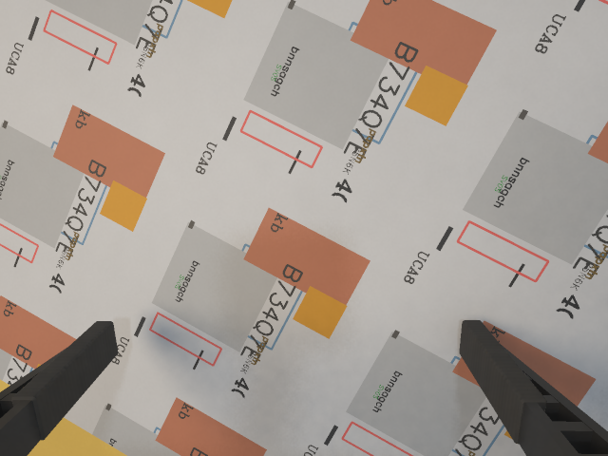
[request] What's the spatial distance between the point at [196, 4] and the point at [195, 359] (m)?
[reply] roughly 0.114 meters
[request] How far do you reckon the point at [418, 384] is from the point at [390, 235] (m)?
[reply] Roughly 0.048 meters in a straight line.
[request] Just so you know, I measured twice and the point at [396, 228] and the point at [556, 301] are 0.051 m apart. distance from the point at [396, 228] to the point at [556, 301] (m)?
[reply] 0.051 meters
